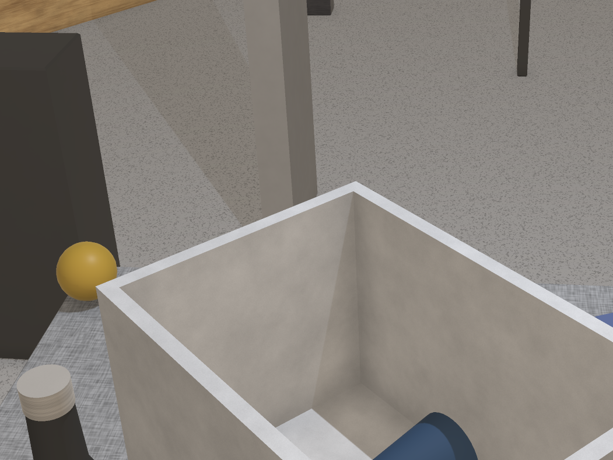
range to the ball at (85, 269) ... 1185 mm
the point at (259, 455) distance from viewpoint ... 694 mm
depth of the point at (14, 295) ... 2204 mm
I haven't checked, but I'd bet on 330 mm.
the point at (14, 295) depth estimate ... 2204 mm
